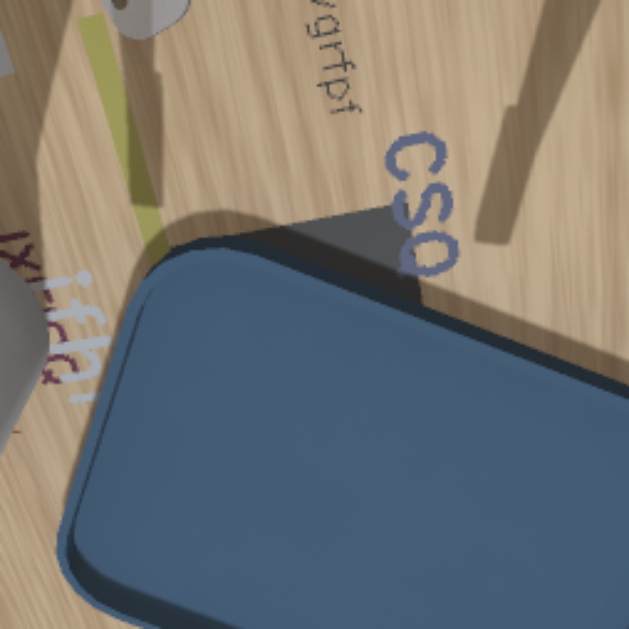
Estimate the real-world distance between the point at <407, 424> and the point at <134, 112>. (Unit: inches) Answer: About 4.8 inches.
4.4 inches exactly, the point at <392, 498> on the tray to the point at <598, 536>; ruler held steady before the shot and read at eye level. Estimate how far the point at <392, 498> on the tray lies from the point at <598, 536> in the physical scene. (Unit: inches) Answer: 4.4 inches.
